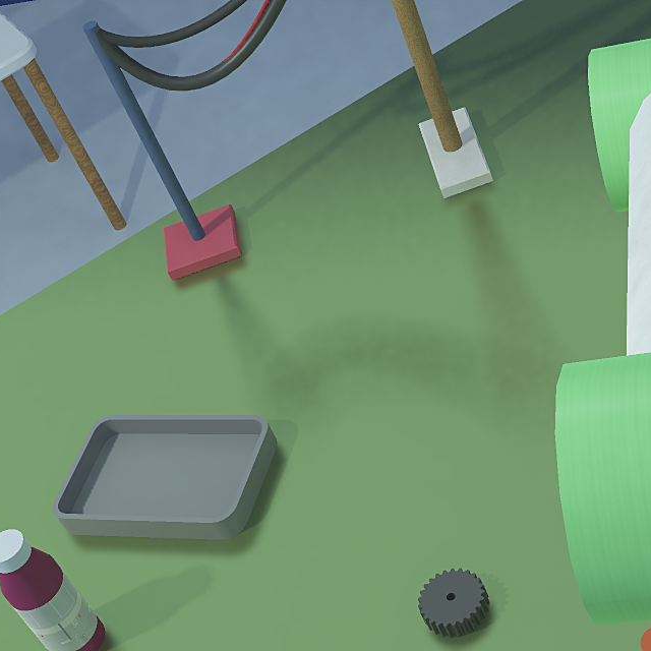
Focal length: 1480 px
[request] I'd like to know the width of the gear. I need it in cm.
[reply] About 4.9 cm.
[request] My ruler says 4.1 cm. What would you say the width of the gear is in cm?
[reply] 4.1 cm
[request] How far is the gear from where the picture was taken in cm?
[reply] The camera is 89.6 cm from the gear.
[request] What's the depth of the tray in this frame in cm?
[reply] The depth is 105.6 cm.
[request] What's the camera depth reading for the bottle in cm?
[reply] 91.6 cm.
